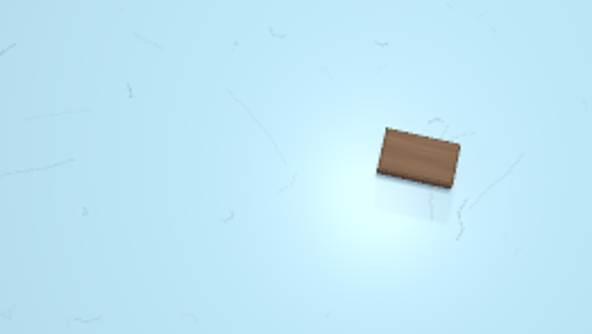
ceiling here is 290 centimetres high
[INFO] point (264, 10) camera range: 27.4 centimetres
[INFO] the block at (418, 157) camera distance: 24.7 centimetres
